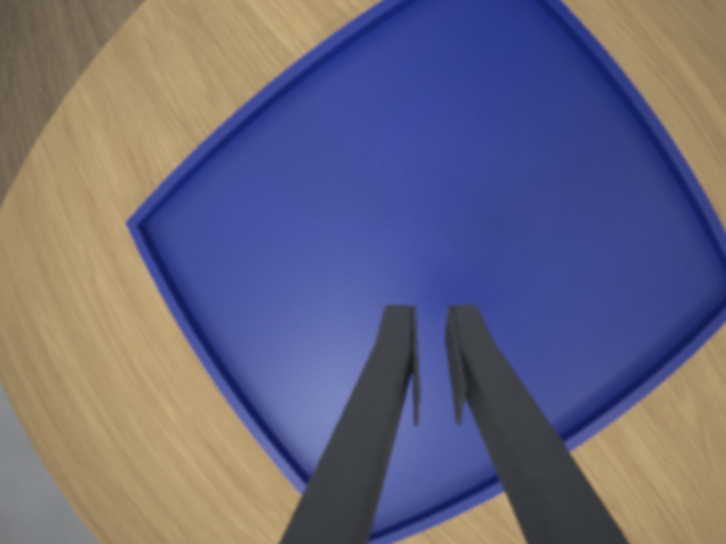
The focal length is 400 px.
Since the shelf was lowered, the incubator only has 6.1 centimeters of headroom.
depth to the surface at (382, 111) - 16.2 centimeters
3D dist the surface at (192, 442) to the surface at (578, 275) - 22 centimeters
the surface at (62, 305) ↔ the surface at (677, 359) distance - 35.9 centimeters
